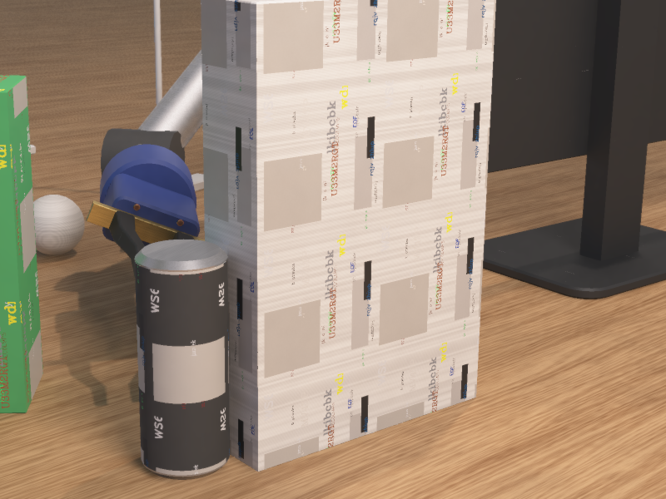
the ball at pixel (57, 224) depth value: 112 centimeters
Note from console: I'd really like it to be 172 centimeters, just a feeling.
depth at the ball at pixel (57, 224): 112 centimeters
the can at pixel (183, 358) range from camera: 69 centimeters
